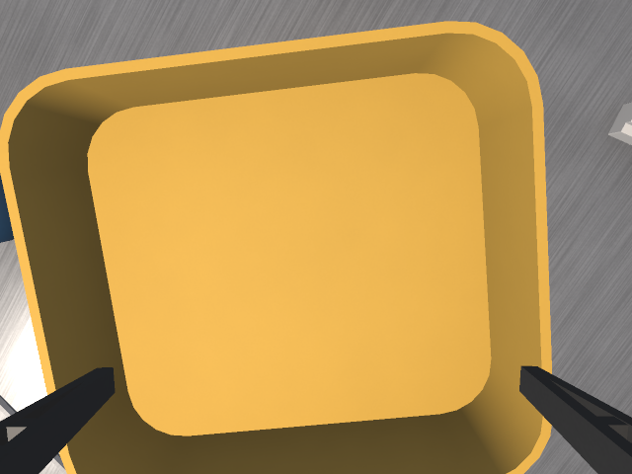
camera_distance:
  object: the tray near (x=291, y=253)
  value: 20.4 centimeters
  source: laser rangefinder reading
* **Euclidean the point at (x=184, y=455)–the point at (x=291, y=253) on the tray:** 12 centimeters
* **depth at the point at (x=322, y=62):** 15.9 centimeters
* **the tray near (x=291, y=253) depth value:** 20.4 centimeters
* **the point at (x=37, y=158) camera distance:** 16.5 centimeters
